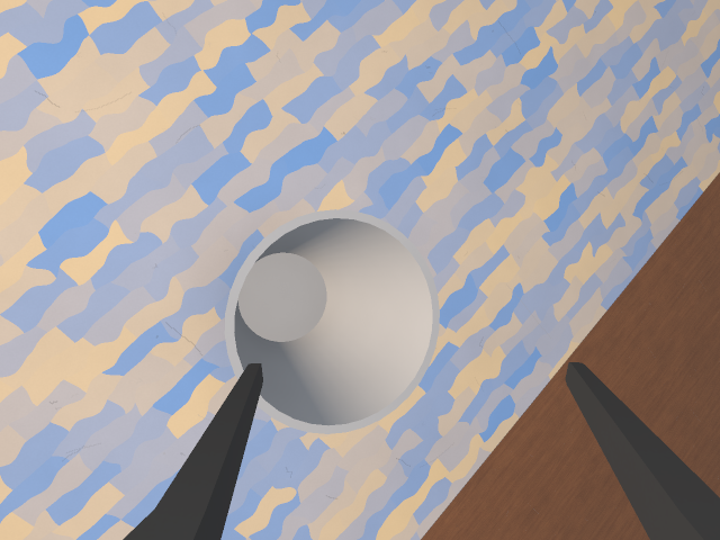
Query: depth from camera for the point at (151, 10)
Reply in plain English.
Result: The depth at the point at (151, 10) is 239 millimetres.
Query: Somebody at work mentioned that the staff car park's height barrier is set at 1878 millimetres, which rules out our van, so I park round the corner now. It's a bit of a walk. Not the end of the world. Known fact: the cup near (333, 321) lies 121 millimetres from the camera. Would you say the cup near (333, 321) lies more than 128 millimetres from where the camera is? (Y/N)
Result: N
